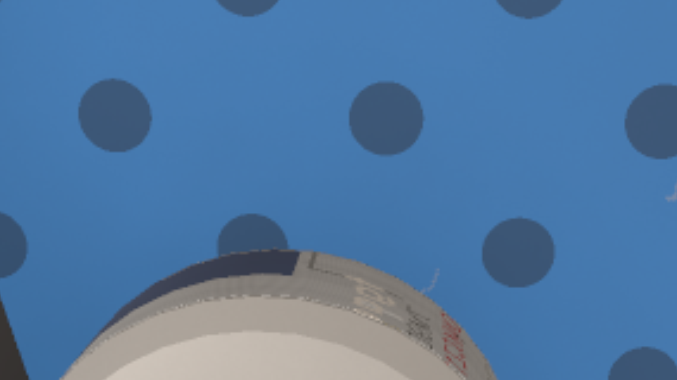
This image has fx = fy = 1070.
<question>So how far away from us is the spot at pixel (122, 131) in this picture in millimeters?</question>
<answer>188</answer>
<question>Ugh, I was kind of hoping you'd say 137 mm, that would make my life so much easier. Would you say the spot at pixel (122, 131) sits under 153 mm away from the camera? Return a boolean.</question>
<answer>false</answer>
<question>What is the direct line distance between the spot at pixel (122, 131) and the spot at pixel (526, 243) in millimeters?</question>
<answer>73</answer>
